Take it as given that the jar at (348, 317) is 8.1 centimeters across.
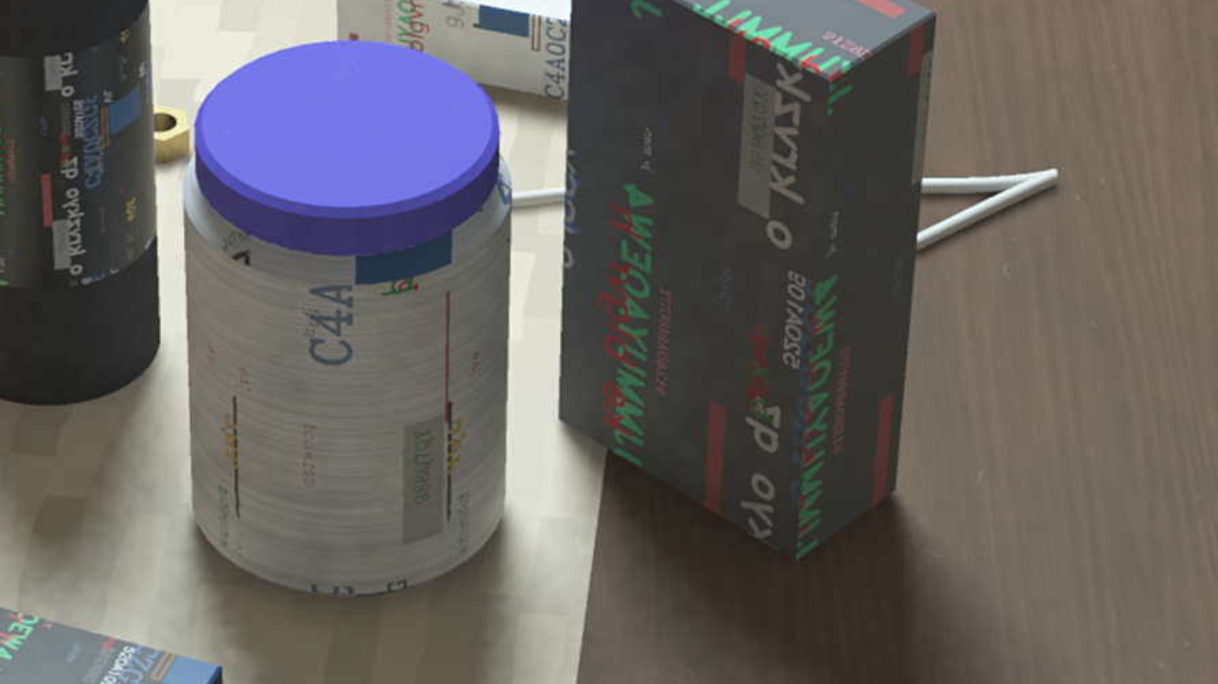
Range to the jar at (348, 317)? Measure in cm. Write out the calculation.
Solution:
True span = 8.1 cm, as given
Opposite edges: (187, 318), (508, 318)
Span in pixels = 508 - 187 = 321 px
Focal length ~ 4700 px
Distance = focal length * true span / span in pixels = 4700 * 8.1 / 321 = 118.6 cm
